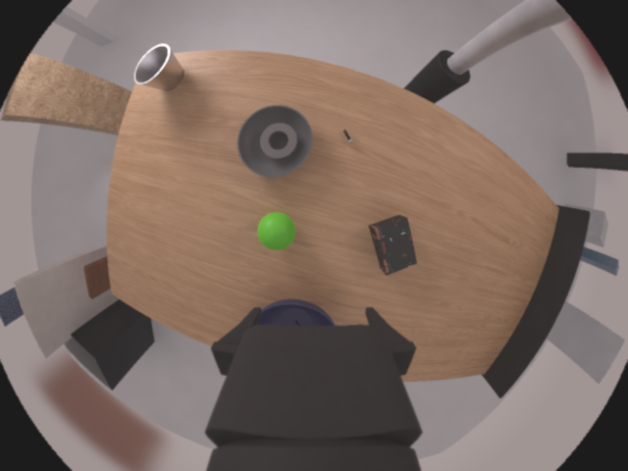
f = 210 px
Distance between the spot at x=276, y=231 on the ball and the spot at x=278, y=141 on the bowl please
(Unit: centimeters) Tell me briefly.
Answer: approx 15.3 cm
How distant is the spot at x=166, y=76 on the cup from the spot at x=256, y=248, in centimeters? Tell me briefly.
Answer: roughly 38.6 cm
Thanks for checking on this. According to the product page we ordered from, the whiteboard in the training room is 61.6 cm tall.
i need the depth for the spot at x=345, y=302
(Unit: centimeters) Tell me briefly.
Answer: Roughly 39.2 cm.
